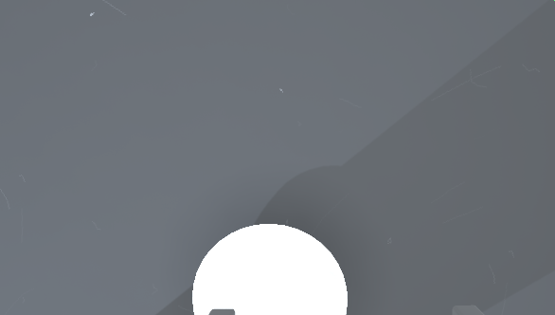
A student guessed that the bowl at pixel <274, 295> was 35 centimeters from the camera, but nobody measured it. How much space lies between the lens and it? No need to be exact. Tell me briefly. Around 25 centimeters.
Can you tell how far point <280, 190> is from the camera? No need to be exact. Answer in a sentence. It's 25 centimeters away.
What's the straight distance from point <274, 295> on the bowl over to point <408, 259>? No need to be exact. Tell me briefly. Around 9 centimeters.
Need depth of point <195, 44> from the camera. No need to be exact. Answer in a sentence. It's about 25 centimeters away.
